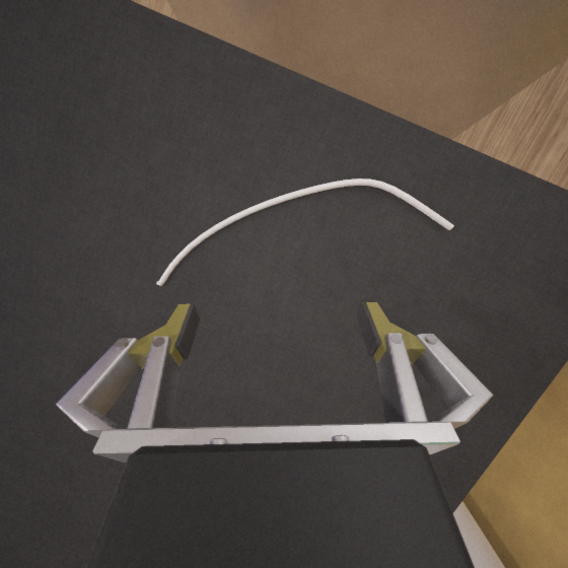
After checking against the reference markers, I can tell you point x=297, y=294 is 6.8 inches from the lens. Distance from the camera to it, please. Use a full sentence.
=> The distance between the lens and point x=297, y=294 is 6.8 inches.
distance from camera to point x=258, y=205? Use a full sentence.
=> Measured from the camera, point x=258, y=205 is 6.3 inches away.
